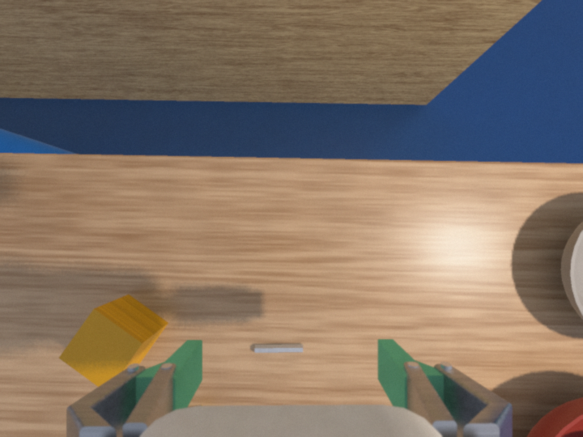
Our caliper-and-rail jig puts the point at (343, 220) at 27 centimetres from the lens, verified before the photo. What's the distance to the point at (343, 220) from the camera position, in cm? 27
